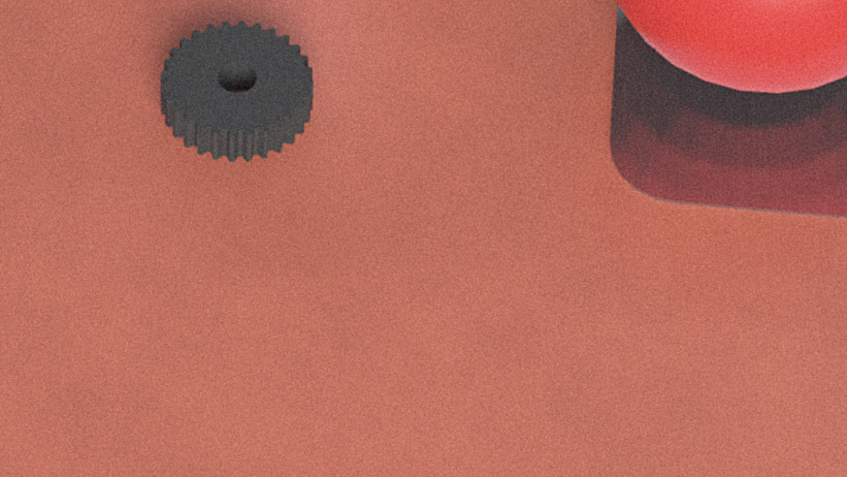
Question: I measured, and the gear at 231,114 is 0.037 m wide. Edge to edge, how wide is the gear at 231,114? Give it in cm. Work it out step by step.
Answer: Real size = 3.7 cm (your figure)
No estimate is needed, so the answer is 3.7 cm.
